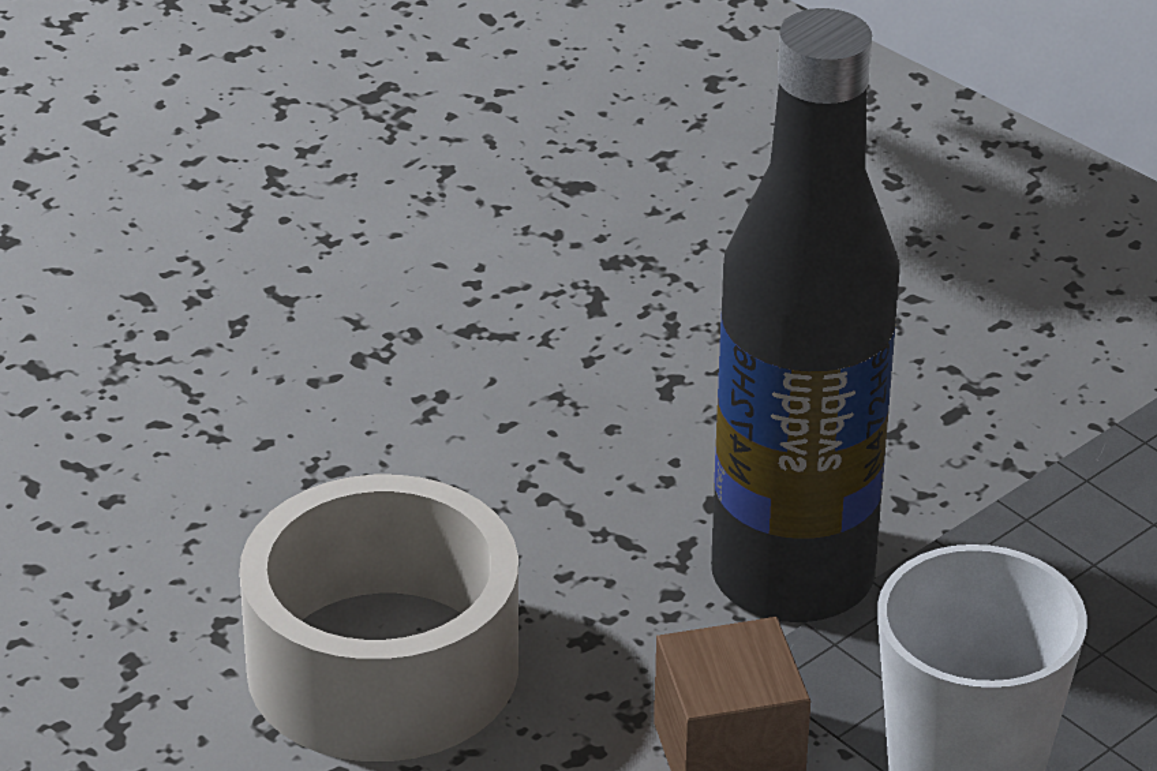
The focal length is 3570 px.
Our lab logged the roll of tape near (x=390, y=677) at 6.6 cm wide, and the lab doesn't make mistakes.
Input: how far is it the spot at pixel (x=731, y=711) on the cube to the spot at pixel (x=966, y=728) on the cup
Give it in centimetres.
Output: Straight line: 6.2 cm.
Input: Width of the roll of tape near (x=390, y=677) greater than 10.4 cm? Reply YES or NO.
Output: NO
